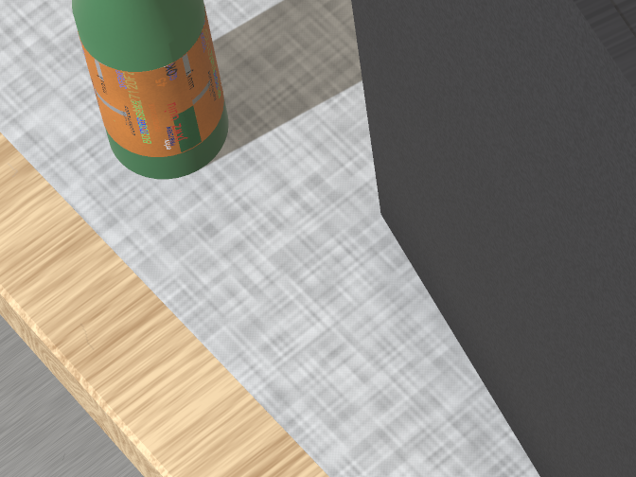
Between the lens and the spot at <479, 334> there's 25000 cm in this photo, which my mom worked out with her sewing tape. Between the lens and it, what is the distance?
That 25000 cm doesn't fit this picture. I'd estimate 97 cm.
